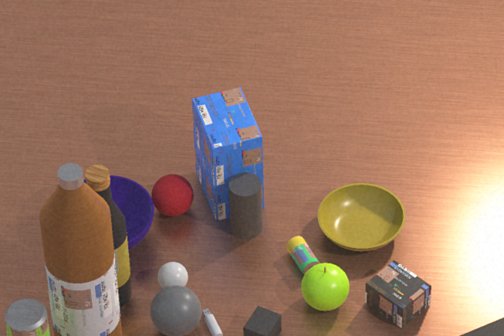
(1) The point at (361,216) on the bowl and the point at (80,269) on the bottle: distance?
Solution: About 0.46 m apart.
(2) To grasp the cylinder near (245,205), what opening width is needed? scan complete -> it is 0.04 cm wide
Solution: I think there's been a mix-up: it looks like 0.04 m, not 0.04 cm.
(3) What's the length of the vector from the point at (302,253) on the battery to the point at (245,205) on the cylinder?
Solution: Roughly 0.1 m in a straight line.
